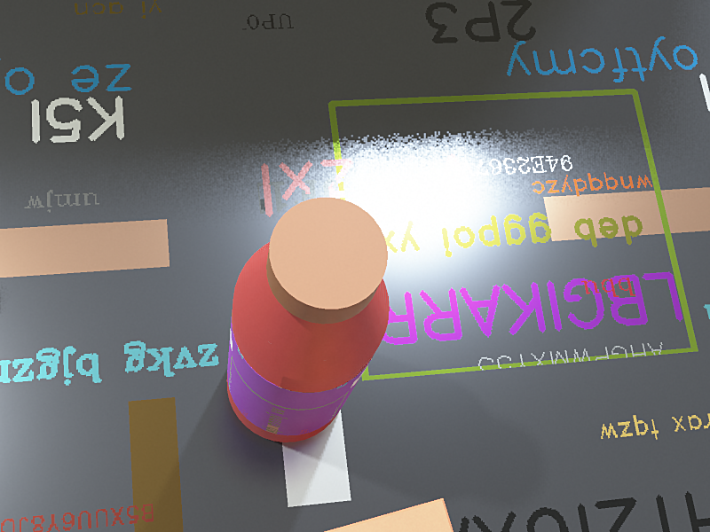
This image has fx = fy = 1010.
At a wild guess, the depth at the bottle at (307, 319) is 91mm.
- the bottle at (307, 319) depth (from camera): 260mm
